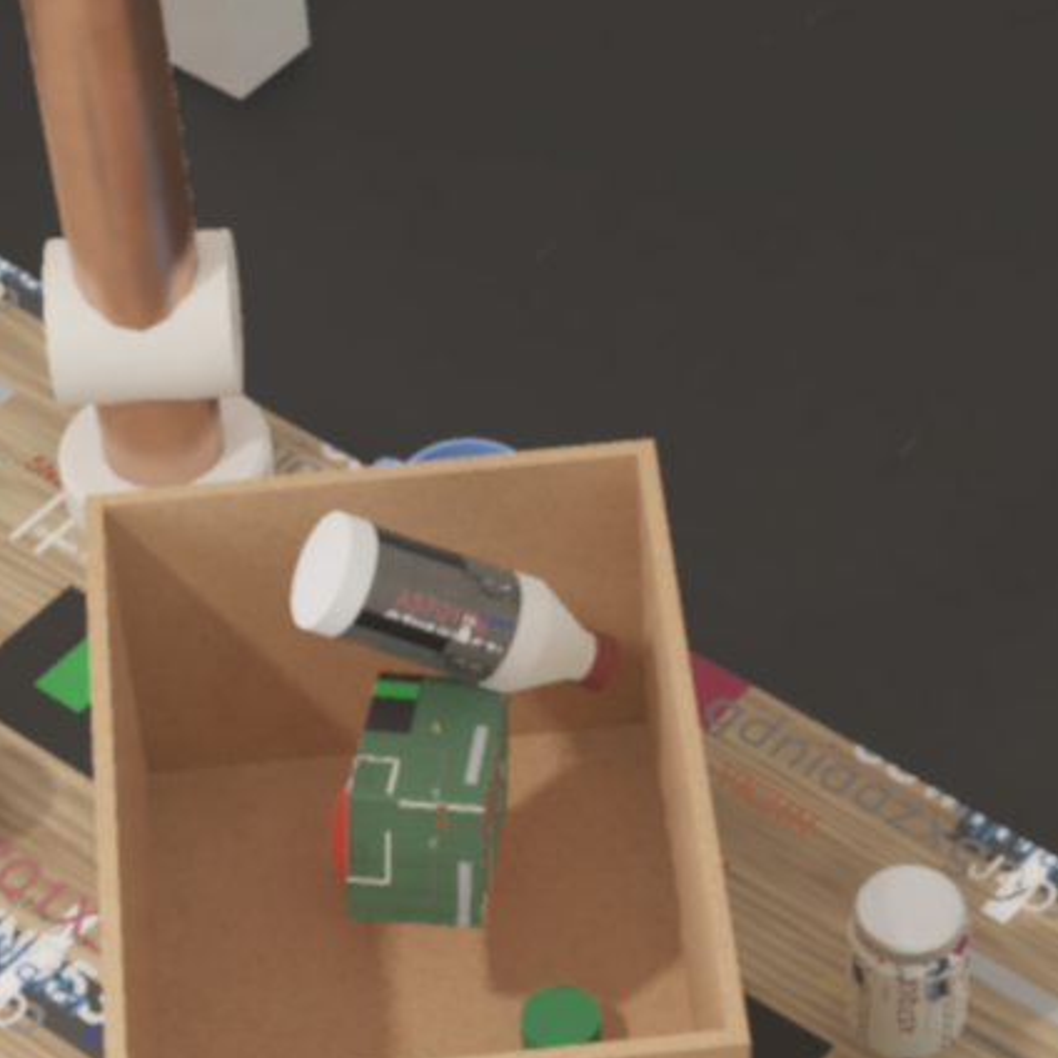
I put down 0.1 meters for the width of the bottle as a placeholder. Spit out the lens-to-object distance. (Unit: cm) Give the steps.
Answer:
Real size ≈ 5.9 cm
Endpoints: (439, 669), (475, 560)
Size in the image = √((475 - 439)² + (669 - 560)²) = 115 px
Focal length ≈ 4420 px
Distance = focal length · real size / size in the image = 4420 · 5.9 / 115 = 226.8 cm
